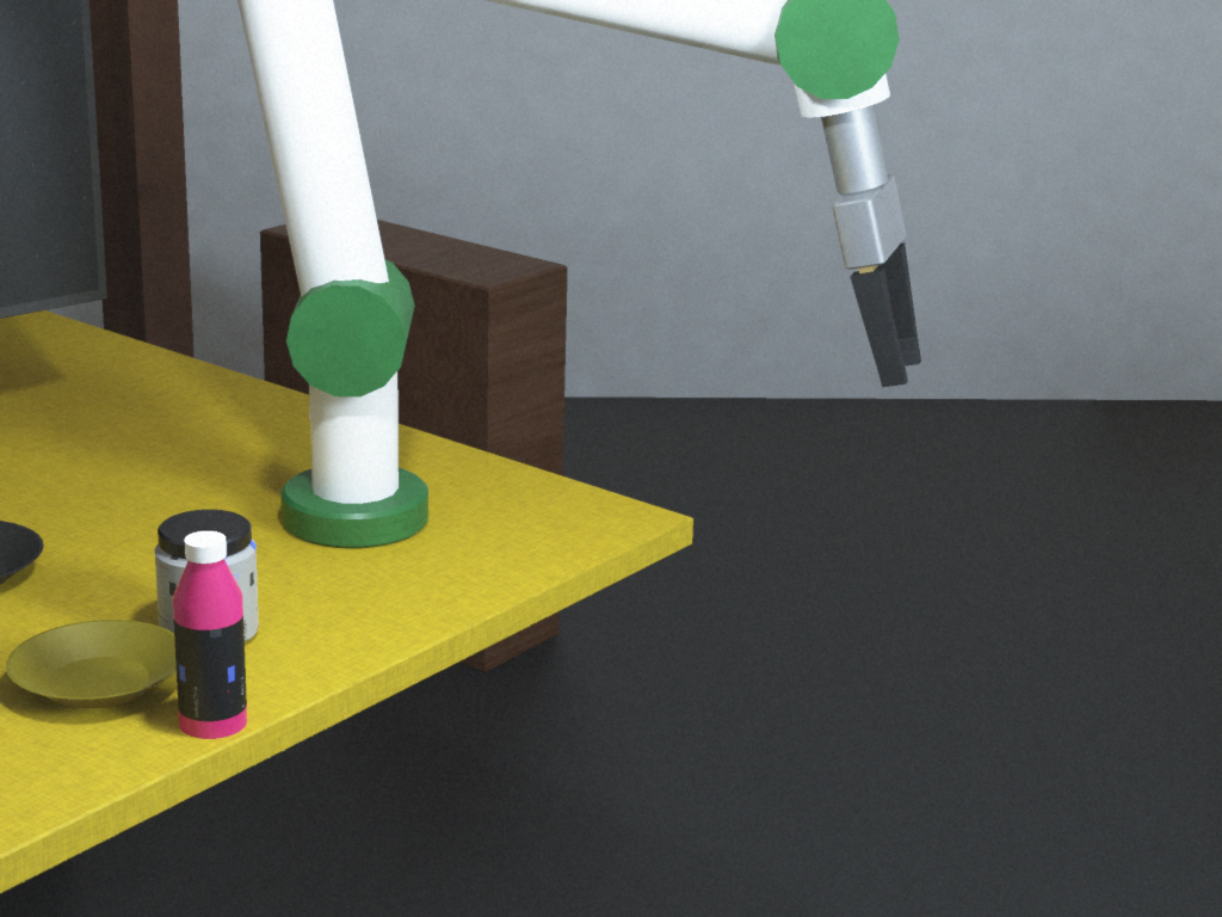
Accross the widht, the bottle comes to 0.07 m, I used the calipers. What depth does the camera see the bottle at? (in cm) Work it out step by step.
True size ~ 7.0 cm, as given
Opposite edges: (174, 636), (243, 633)
Apparent size = sqrt((243 - 174)**2 + (636 - 633)**2) = 69 px
Focal length ~ 2000 px
Distance = focal length * true size / apparent size = 2000 * 7.0 / 69 = 202.9 cm
